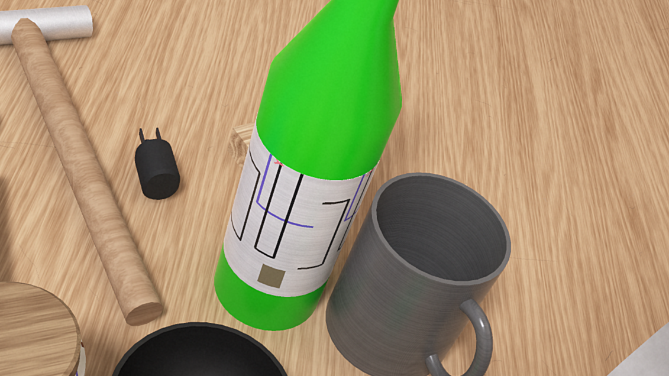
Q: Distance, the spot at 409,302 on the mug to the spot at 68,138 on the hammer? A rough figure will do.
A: 11 inches.
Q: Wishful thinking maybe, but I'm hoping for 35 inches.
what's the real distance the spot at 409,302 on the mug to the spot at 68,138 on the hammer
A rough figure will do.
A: 11 inches.
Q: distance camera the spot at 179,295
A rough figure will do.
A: 22 inches.
